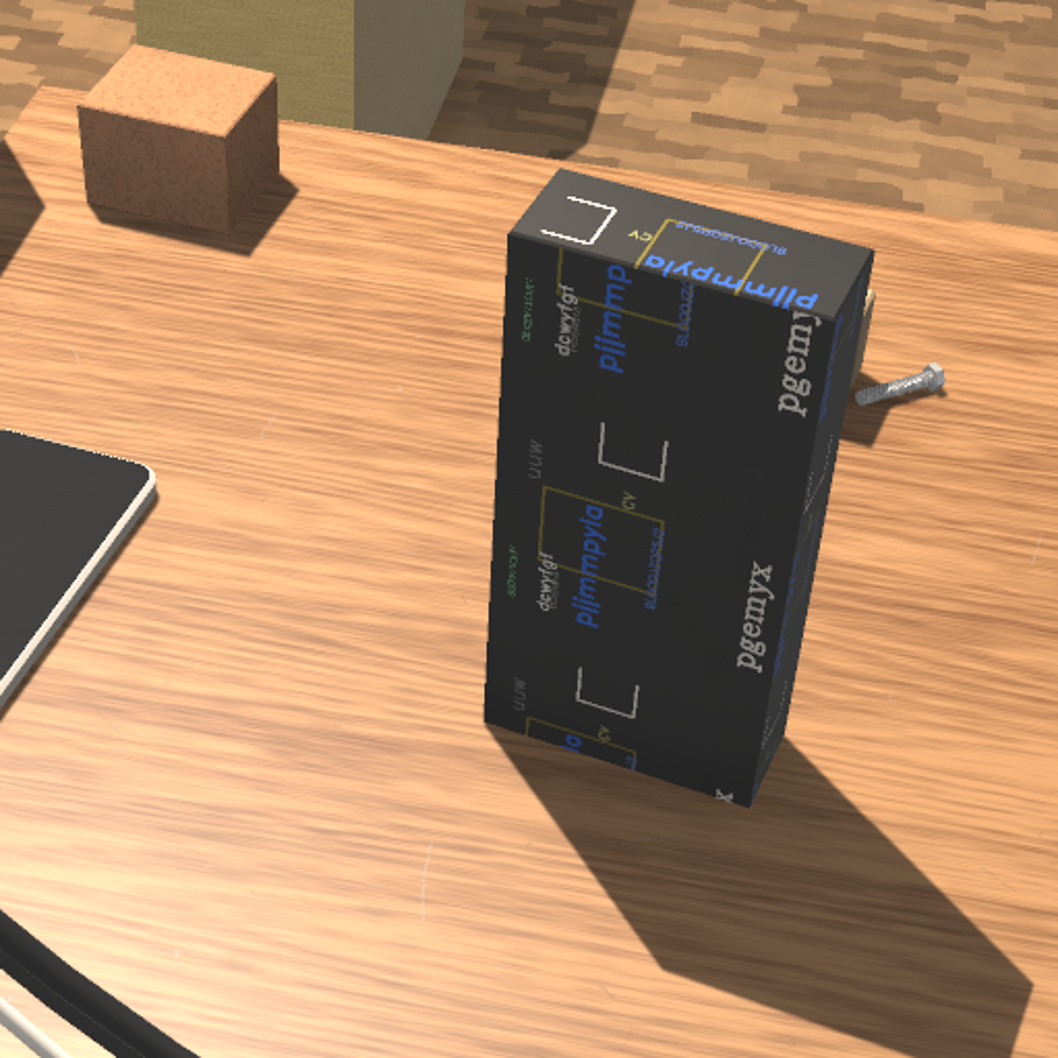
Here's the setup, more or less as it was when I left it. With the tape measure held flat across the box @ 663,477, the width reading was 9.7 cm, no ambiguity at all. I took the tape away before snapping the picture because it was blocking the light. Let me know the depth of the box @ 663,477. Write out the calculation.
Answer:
True span ≈ 9.7 cm (from the question)
Endpoints: (497, 458), (823, 519)
Apparent span = √((823 - 497)² + (519 - 458)²) = 332 px
Focal length ≈ 2220 px
Depth = focal length · true span / apparent span = 2220 · 9.7 / 332 = 64.9 cm
